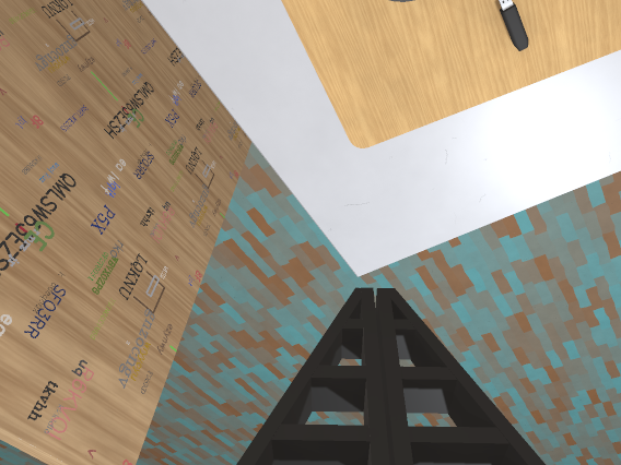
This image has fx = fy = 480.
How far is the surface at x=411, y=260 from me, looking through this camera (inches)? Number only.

63

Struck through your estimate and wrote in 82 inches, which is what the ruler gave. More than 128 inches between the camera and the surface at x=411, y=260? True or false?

false

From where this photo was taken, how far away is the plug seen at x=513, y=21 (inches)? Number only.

19

